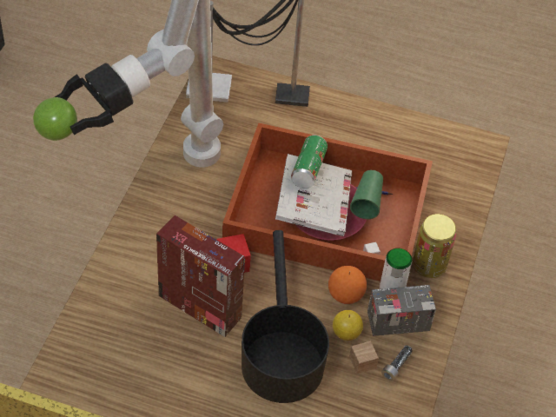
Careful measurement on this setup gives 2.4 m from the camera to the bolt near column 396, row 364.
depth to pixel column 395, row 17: 4.16 m.
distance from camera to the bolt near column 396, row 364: 2.4 m.
